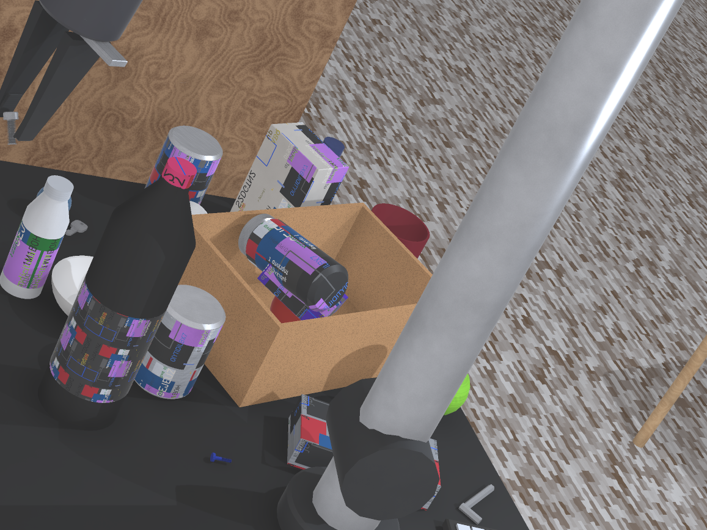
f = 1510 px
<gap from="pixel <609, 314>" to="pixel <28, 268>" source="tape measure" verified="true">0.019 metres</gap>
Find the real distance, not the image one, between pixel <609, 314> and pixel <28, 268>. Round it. About 2.4 metres, going by the photo. Is 0.019 metres a typo?
